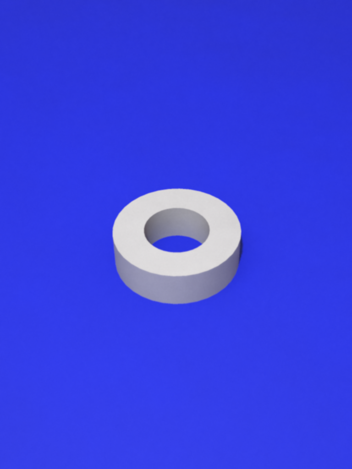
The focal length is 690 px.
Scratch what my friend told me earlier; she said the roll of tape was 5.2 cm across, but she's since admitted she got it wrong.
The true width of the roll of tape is 6 cm.
